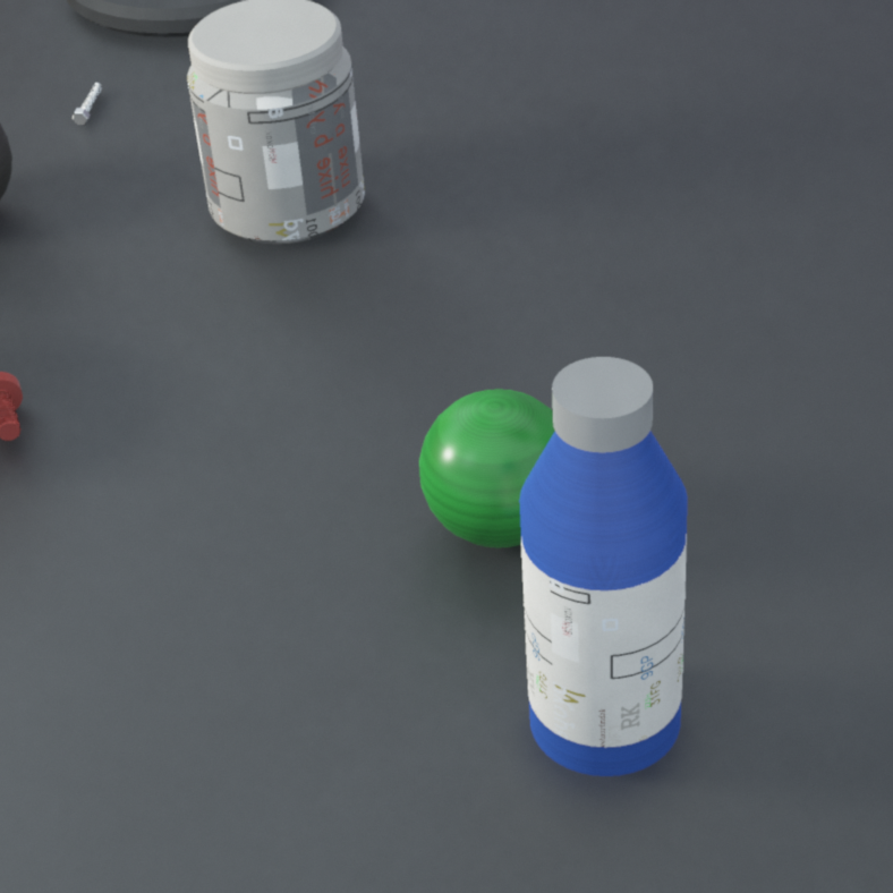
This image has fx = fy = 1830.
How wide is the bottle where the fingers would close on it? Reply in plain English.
Something like 51 mm.
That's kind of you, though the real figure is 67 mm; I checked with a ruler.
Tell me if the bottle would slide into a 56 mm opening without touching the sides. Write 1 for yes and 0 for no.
0
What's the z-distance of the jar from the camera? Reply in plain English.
The camera is 1108 mm from the jar.
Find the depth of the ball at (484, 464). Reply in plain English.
888 mm.
